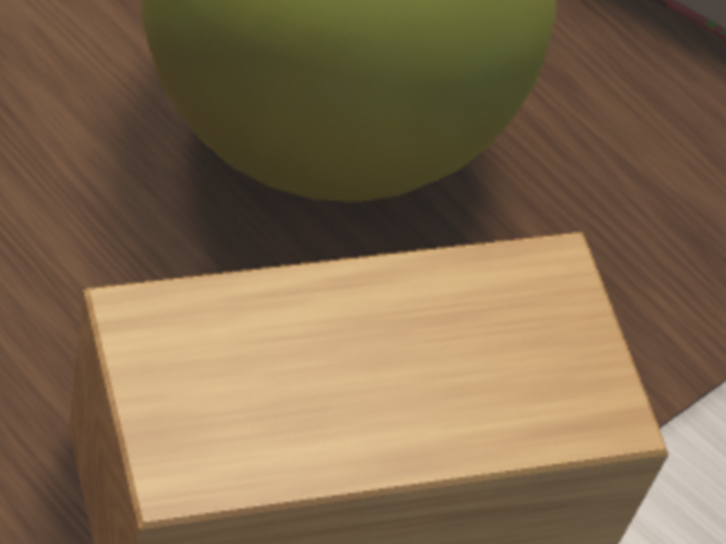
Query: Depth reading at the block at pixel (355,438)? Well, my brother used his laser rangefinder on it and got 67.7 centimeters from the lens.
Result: 67.7 centimeters.
